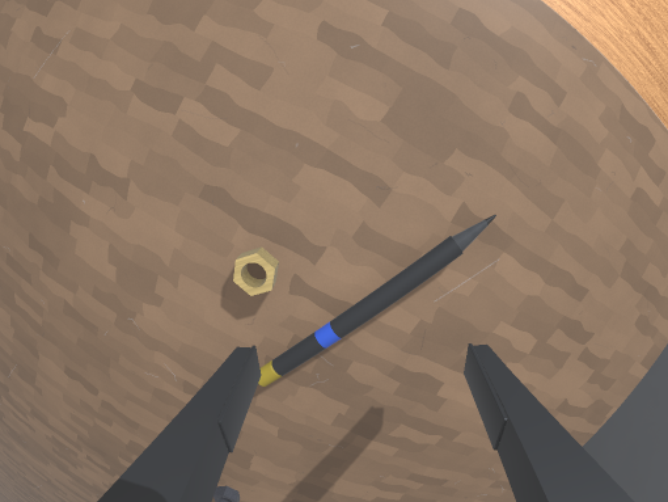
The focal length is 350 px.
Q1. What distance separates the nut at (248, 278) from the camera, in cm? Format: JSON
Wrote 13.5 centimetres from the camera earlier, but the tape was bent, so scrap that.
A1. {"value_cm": 14}

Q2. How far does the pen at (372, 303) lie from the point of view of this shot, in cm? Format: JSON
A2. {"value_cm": 13.6}

